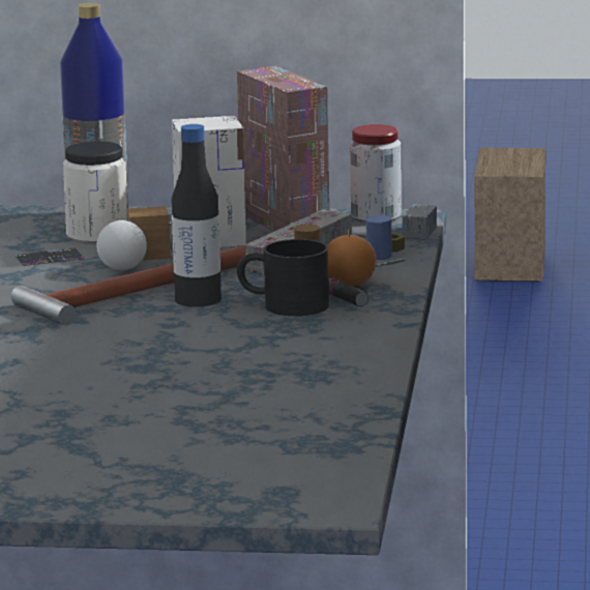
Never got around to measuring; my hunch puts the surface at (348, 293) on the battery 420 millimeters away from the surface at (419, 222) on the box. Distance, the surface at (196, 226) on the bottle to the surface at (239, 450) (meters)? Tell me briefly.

approx 0.53 m

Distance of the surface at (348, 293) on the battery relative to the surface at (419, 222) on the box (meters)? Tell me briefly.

Just about 0.3 m.

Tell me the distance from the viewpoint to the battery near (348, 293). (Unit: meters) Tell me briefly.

I'd estimate 3.53 m.

